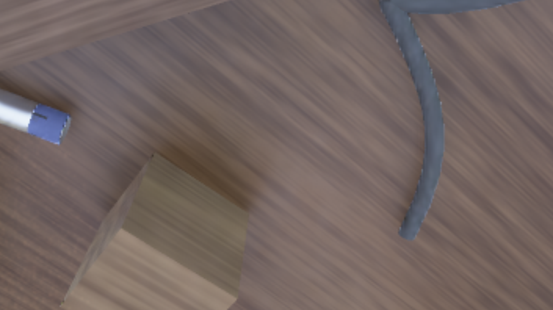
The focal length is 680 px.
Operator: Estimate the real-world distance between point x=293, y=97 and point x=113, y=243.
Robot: roughly 2.9 inches
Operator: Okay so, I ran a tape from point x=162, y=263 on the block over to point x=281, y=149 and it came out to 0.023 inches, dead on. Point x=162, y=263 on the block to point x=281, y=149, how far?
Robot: I think there's been a mix-up: it looks like 2.4 inches, not 0.023 inches.
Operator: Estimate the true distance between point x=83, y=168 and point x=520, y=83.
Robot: roughly 5.9 inches
